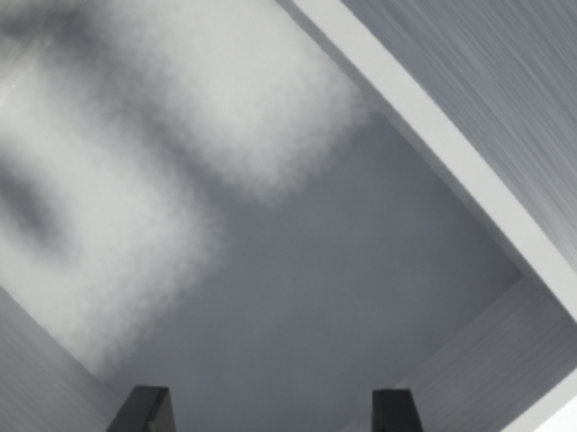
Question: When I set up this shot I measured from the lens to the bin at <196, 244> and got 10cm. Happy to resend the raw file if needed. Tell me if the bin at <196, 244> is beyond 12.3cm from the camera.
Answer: no

